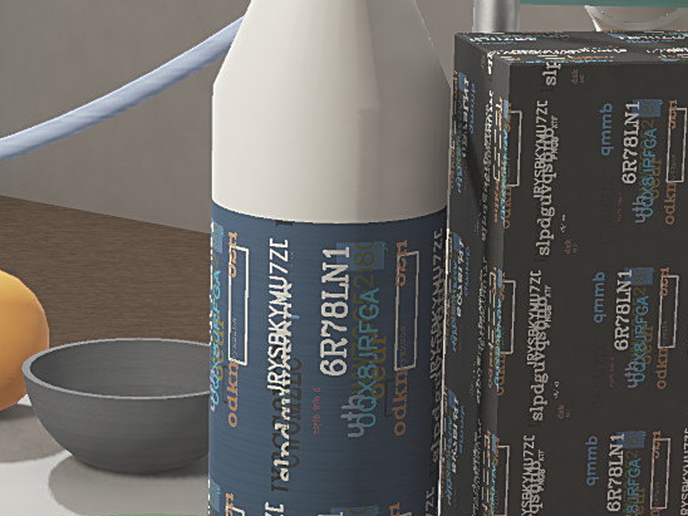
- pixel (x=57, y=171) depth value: 5.448 metres
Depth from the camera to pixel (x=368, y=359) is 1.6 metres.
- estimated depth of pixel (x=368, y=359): 1.6 metres
